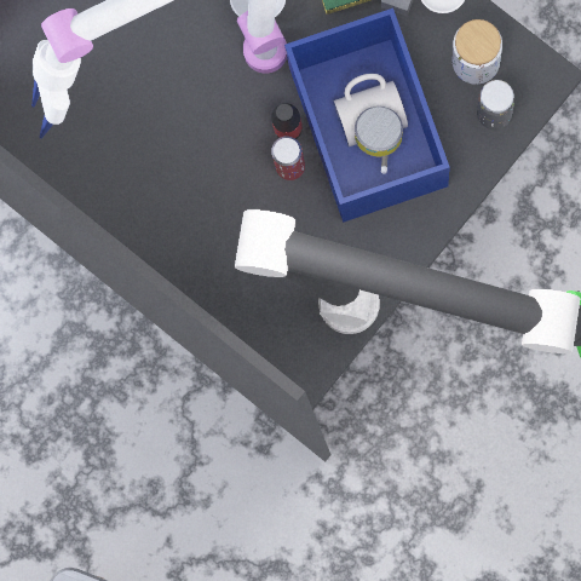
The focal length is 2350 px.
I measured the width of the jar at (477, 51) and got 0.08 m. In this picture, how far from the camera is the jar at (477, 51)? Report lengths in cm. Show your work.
Physical size: about 8.0 cm (your figure)
Endpoints: (453, 52), (500, 52)
Size in pixels = 500 - 453 = 47 px
Distance from the camera = focal length * physical size / size in pixels = 2350 * 8.0 / 47 = 400.0 cm
